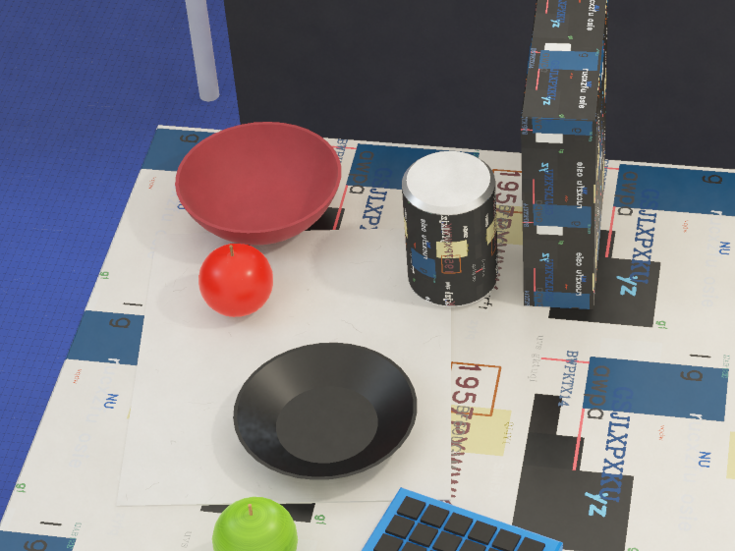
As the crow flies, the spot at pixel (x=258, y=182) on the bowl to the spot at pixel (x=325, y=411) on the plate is 0.3 m.
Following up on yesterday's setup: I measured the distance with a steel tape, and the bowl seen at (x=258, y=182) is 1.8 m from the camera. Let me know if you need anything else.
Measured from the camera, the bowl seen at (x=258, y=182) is 1.8 m away.
